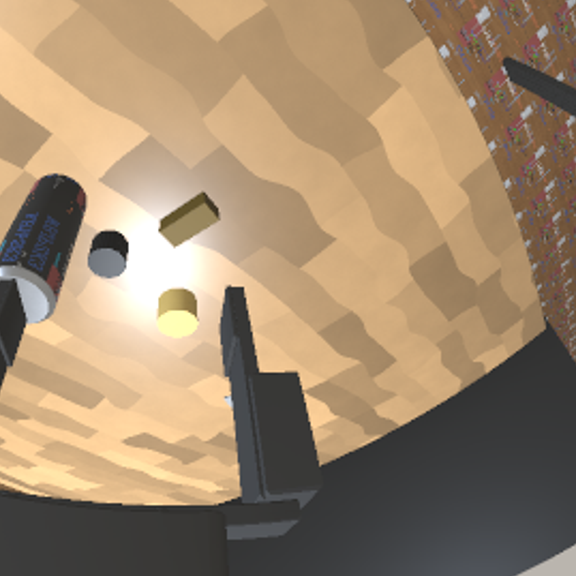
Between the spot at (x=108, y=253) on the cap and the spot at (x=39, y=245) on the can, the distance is 104 millimeters.
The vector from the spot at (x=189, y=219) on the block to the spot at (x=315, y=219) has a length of 125 millimeters.
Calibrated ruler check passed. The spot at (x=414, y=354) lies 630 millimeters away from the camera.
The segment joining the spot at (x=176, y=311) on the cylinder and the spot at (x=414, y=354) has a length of 393 millimeters.
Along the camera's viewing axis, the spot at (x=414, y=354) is 630 millimeters out.
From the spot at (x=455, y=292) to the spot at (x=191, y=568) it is 542 millimeters.
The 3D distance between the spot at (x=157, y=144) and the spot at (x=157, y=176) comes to 31 millimeters.
